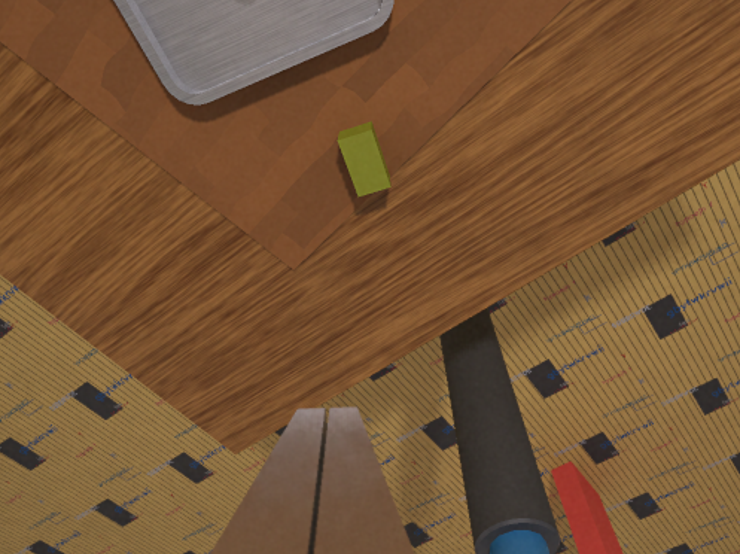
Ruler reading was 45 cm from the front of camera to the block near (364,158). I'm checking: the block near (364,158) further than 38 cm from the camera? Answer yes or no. yes
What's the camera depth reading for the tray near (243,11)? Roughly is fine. 42 cm from the camera.
